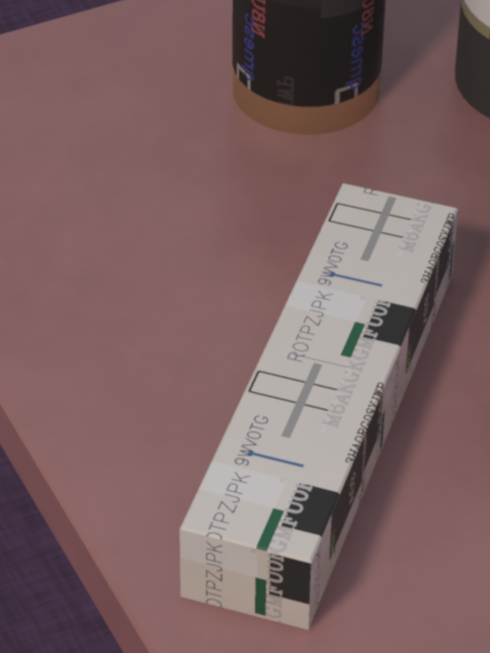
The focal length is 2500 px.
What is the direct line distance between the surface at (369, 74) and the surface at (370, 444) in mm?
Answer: 216
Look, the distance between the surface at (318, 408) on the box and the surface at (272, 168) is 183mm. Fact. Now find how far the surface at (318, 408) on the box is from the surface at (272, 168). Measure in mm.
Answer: 183
